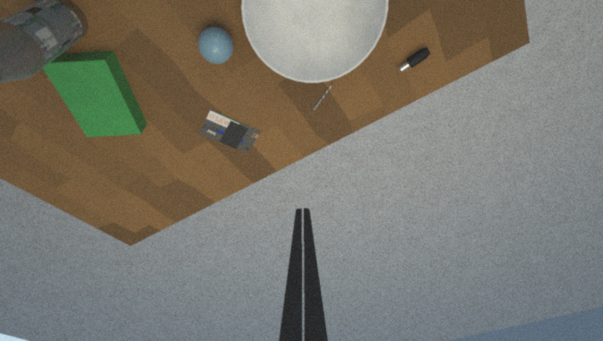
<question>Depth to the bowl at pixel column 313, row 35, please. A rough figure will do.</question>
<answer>Relative to the camera, the bowl at pixel column 313, row 35 sits at a depth of 40 cm.</answer>
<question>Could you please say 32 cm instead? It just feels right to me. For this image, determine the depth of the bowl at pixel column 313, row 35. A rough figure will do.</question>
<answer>The bowl at pixel column 313, row 35 sits 40 cm from the camera.</answer>
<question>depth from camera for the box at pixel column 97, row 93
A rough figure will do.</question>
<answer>Relative to the camera, the box at pixel column 97, row 93 sits at a depth of 42 cm.</answer>
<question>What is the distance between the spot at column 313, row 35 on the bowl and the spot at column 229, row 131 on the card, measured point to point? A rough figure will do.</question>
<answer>The distance from the spot at column 313, row 35 on the bowl to the spot at column 229, row 131 on the card is 20 cm.</answer>
